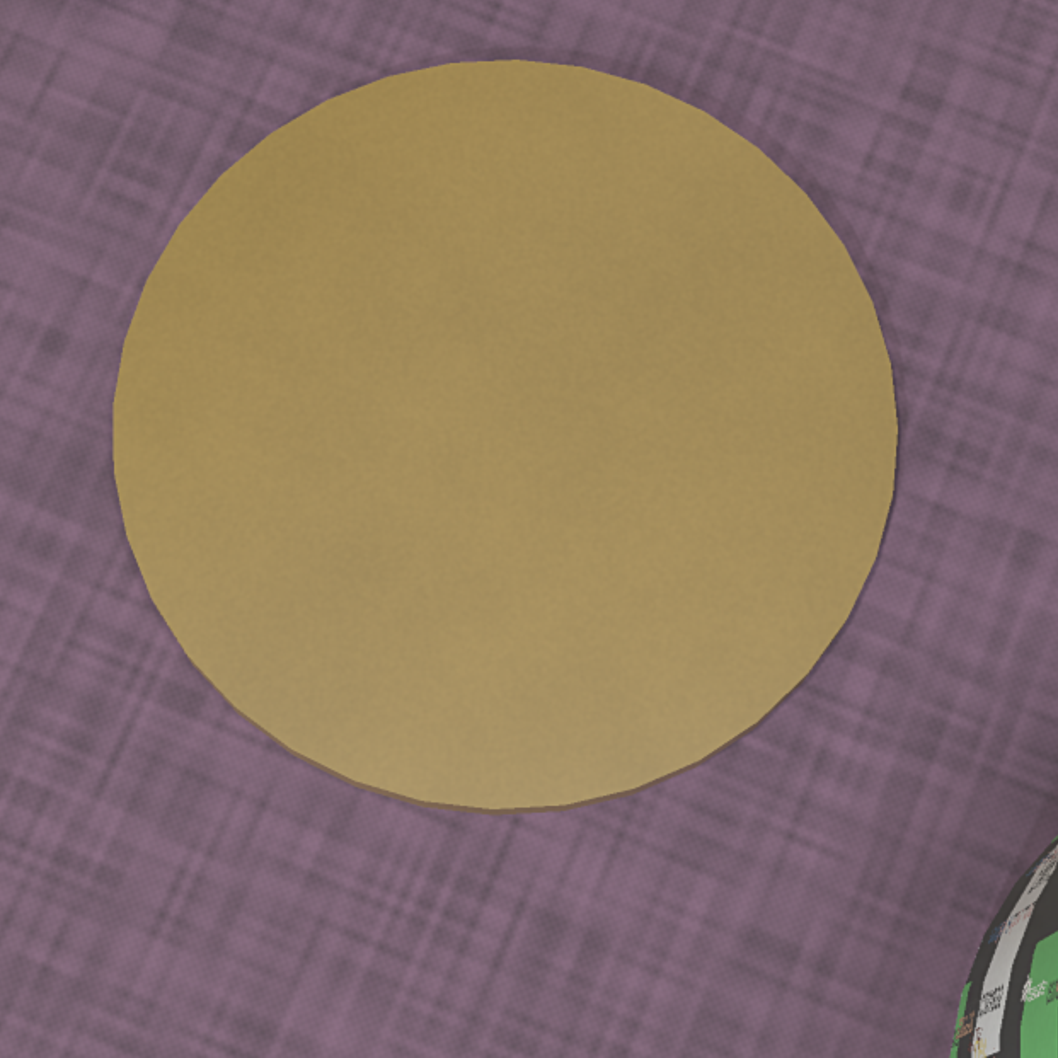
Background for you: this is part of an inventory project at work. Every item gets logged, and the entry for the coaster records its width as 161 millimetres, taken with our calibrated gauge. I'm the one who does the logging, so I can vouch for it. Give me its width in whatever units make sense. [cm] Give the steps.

Real size: about 16.1 cm (given)
Answer: 16.1 cm
